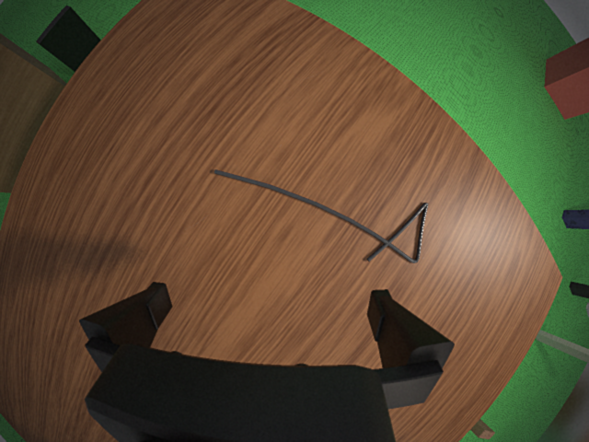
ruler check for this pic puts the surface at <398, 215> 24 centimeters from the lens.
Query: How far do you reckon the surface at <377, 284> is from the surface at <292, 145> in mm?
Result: Straight line: 158 millimetres.
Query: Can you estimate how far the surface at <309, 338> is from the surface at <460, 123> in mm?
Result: I get 1385 millimetres.
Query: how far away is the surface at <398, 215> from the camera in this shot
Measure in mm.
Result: 240 millimetres from the camera.
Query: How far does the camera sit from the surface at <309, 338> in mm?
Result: It's 234 millimetres away.
